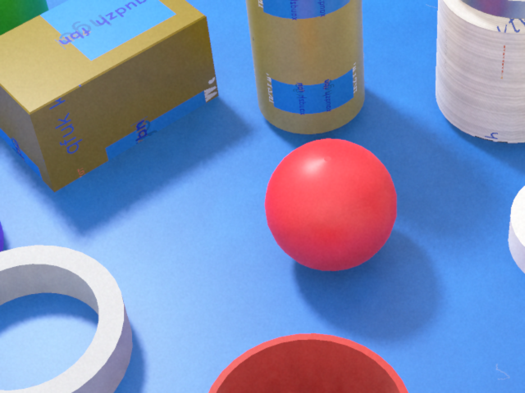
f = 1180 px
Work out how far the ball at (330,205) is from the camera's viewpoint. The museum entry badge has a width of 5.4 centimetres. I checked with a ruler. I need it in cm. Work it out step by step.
Real size ≈ 6.5 cm
Opposite edges: (265, 205), (396, 205)
Size in the image = 396 - 265 = 131 px
Distance = focal length × real size / size in the image = 1180 × 6.5 / 131 = 58.5 cm
